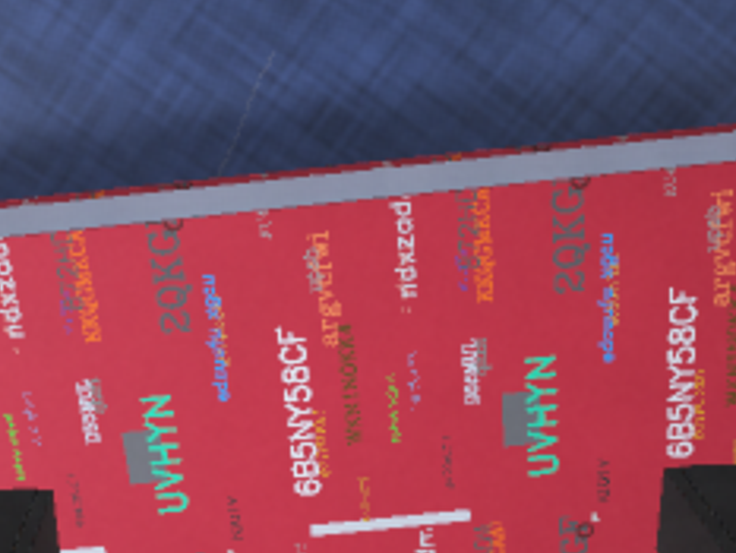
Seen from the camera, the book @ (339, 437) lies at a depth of 21.1 cm.
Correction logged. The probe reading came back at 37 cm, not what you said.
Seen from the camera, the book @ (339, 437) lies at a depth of 37 cm.
